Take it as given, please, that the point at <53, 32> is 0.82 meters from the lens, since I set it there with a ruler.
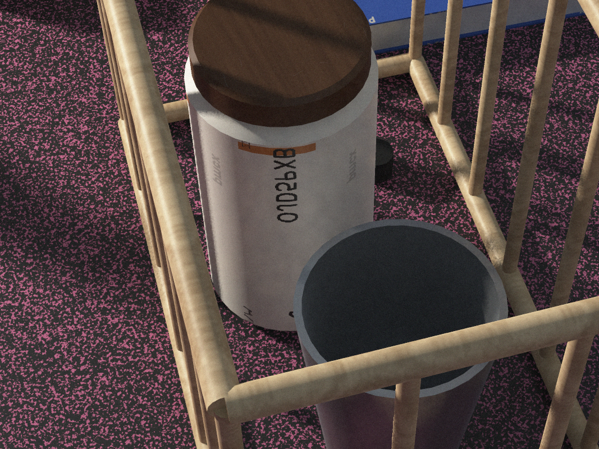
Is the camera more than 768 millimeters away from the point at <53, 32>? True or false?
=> True.
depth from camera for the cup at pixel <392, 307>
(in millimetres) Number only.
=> 607
